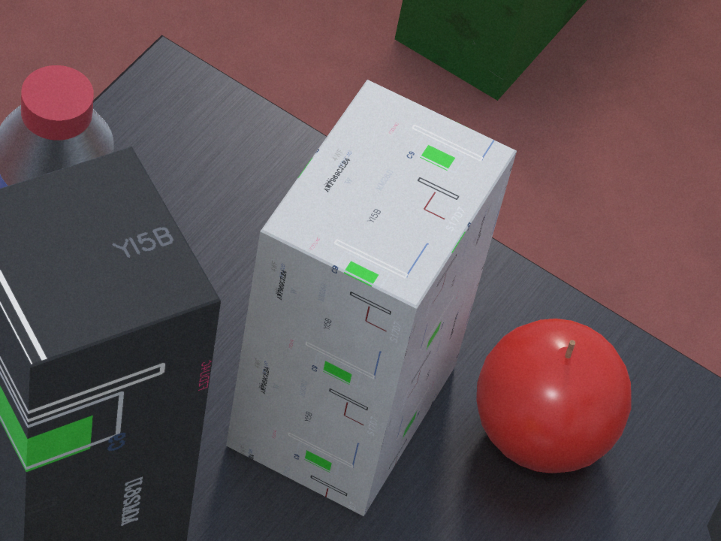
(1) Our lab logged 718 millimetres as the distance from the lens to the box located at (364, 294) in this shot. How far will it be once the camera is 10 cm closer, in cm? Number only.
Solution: 61.8
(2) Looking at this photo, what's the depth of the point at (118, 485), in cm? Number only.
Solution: 72.1
